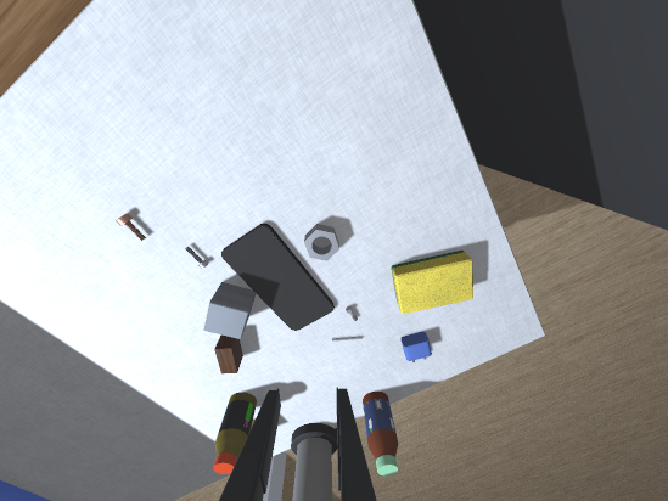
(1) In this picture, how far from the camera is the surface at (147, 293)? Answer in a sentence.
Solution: The camera sees the surface at (147, 293) at a depth of 0.396 metres.
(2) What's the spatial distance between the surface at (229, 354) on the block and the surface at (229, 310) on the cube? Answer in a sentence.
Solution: Taking depth into account, the surface at (229, 354) on the block and the surface at (229, 310) on the cube are 0.091 metres apart.
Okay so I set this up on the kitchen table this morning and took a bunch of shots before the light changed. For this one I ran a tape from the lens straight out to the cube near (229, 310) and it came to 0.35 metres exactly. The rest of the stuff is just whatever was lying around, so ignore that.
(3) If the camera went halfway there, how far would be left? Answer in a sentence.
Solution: That comes to 0.175 metres.
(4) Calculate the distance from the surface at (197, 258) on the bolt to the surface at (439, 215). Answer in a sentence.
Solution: A string stretched from the surface at (197, 258) on the bolt to the surface at (439, 215) would measure 0.308 metres.
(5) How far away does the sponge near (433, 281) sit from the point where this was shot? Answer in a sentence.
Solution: Measured from the camera, the sponge near (433, 281) is 0.361 metres away.
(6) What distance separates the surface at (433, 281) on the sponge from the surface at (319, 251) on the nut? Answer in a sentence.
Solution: The vector from the surface at (433, 281) on the sponge to the surface at (319, 251) on the nut has a length of 0.151 metres.
